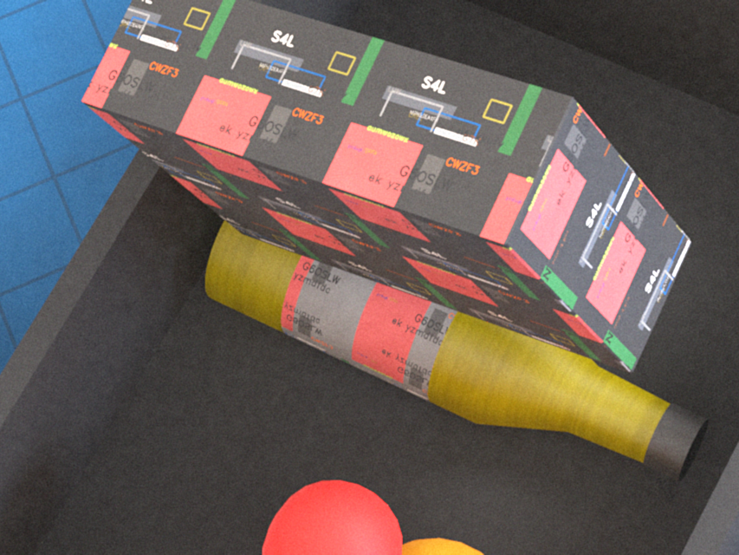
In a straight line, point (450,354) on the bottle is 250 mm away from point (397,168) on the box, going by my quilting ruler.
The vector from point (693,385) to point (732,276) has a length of 77 mm.
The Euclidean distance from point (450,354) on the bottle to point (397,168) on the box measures 250 mm.
